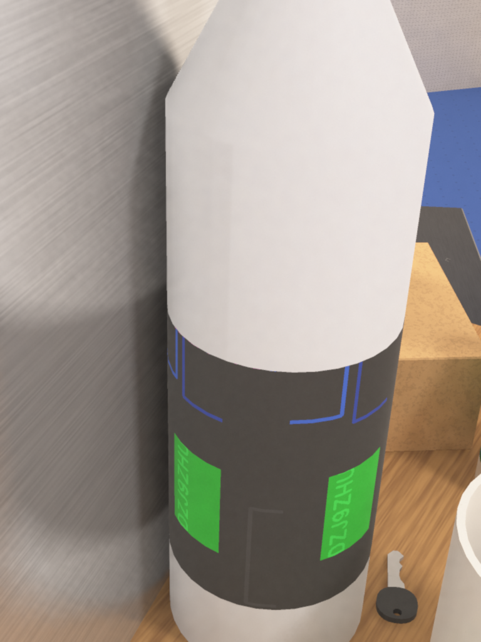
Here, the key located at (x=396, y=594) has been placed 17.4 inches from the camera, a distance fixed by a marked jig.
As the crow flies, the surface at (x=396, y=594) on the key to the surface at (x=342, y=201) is 8.9 inches.
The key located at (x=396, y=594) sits 17.4 inches from the camera.
